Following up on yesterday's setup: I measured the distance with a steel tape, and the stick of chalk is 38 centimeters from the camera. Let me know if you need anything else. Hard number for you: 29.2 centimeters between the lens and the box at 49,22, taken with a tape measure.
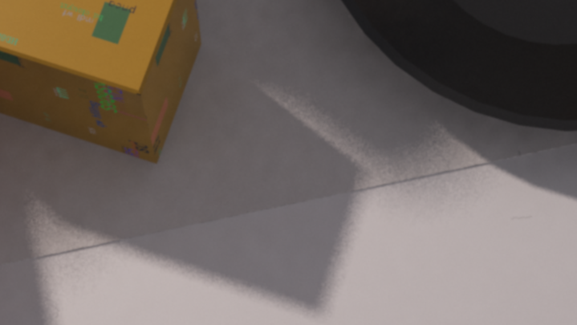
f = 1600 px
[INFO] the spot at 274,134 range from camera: 33.3 centimeters
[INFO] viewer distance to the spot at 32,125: 33.3 centimeters
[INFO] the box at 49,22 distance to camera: 29.2 centimeters
